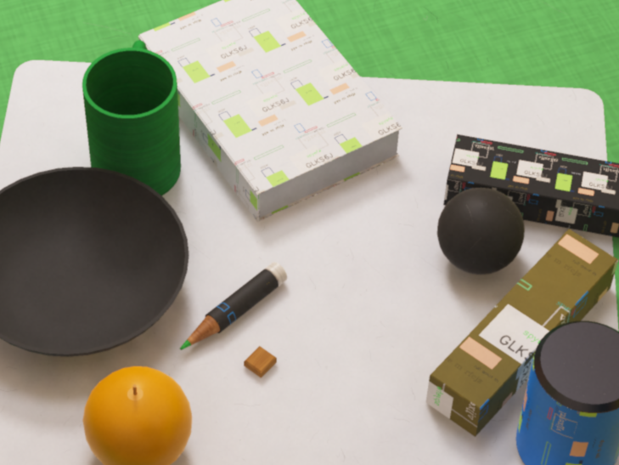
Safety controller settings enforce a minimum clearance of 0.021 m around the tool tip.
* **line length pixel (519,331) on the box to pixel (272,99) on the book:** 0.291 m
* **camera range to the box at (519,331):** 1.311 m
